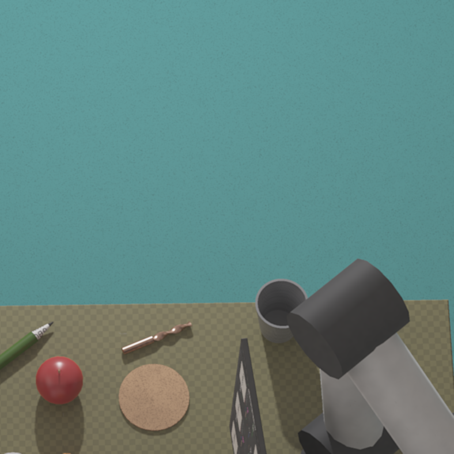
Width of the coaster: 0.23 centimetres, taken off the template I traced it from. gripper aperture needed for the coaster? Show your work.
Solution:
0.23 centimetres can't be right, so I'll go by the picture.
Distance from the camera ≈ 408.8 cm
Edges: (118, 397), (188, 397)
Span in the image = 188 - 118 = 70 px
Focal length ≈ 2950 px
True span = distance from the camera · span in the image / focal length = 408.8 · 70 / 2950 = 9.7 cm
